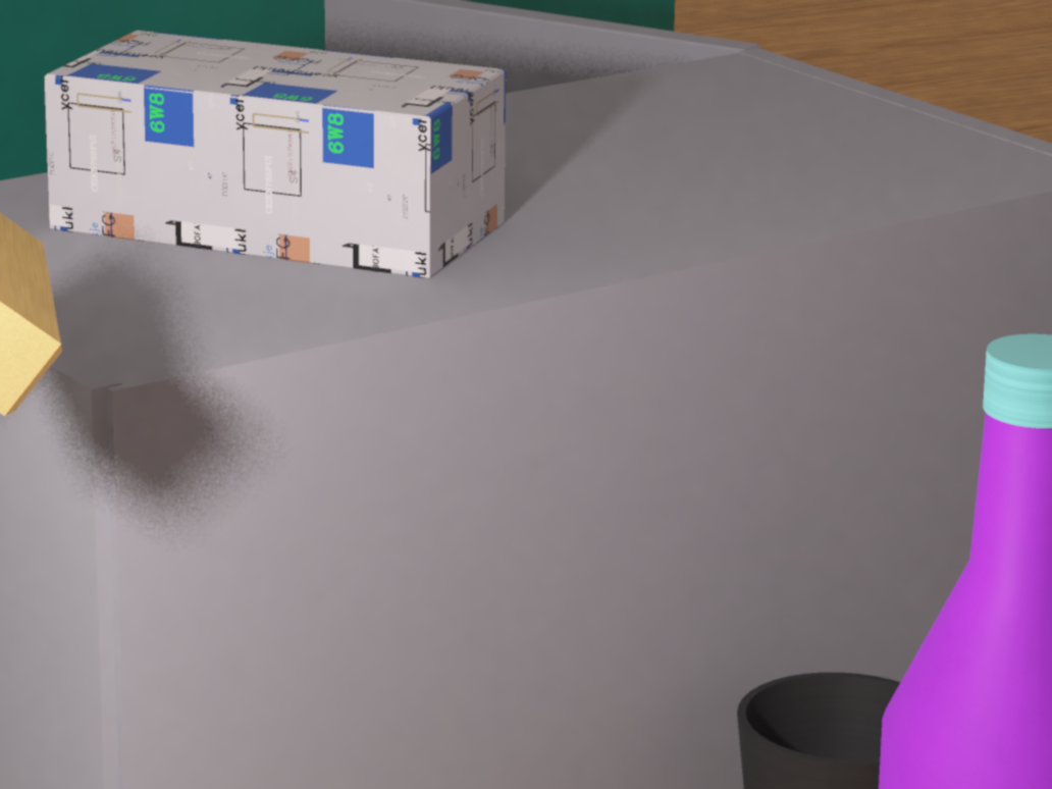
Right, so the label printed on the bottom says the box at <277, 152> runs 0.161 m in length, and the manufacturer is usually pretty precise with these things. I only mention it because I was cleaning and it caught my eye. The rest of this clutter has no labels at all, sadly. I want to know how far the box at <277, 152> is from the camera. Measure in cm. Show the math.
Real span ~ 16.1 cm (from the question)
Edge pixels: (47, 129), (504, 177)
Apparent span = sqrt((504 - 47)**2 + (177 - 129)**2) = 460 px
Focal length ~ 3430 px
Depth = focal length * real span / apparent span = 3430 * 16.1 / 460 = 120.1 cm
